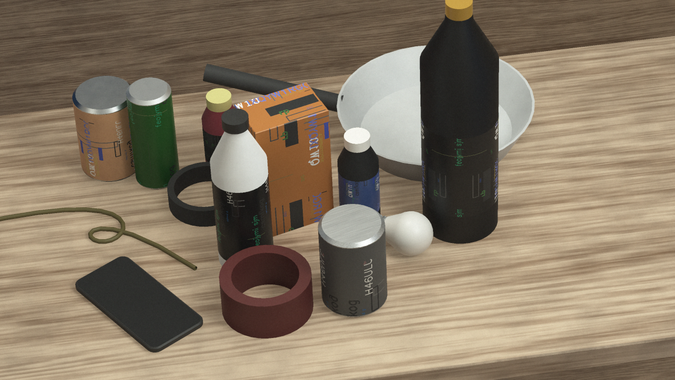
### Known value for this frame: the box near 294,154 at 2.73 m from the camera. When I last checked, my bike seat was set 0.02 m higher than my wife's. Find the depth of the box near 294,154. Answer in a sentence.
I'll go with the given 2.73 m.

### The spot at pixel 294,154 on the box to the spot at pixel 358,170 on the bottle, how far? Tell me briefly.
Straight line: 0.08 m.

